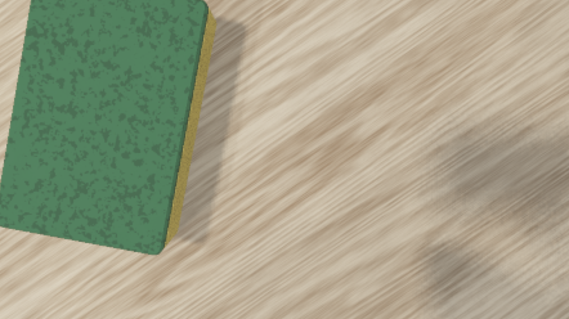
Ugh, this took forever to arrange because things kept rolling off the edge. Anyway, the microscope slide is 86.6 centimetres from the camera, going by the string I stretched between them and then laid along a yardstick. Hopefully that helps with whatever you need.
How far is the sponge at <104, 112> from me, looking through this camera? 21.1 centimetres
